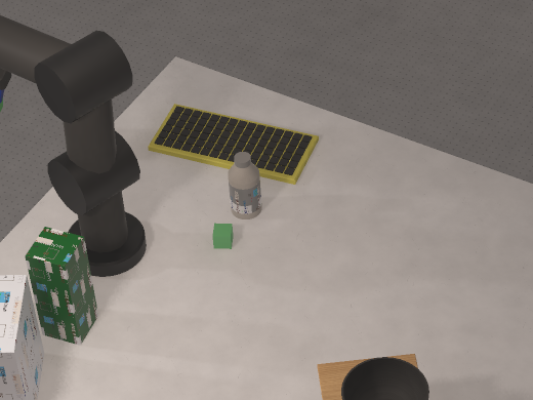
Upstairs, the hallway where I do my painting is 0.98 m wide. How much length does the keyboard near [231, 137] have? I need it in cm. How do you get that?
Depth ≈ 317.9 cm
Endpoints: (159, 126), (306, 160)
Size in the image = sqrt((306 - 159)^2 + (160 - 126)^2) = 151 px
Focal length ≈ 1660 px
Actual size = depth * size in the image / focal length = 317.9 * 151 / 1660 = 28.9 cm
